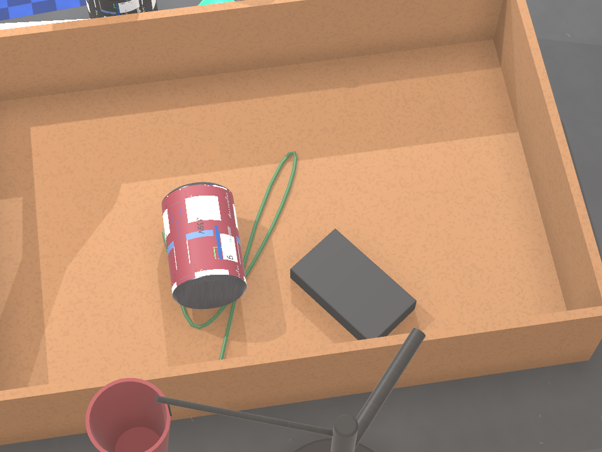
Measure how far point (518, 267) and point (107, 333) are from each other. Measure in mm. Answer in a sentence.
The direct distance between point (518, 267) and point (107, 333) works out to 426 mm.
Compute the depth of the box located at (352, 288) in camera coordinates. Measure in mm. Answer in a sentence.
The depth at the box located at (352, 288) is 1305 mm.
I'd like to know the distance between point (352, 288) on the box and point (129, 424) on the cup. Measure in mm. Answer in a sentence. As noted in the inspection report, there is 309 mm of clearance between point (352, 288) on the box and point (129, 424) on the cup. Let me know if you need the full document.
A straight line from point (352, 288) on the box to point (129, 424) on the cup would be 309 mm long.
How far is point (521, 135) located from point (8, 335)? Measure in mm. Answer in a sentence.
The vector from point (521, 135) to point (8, 335) has a length of 580 mm.
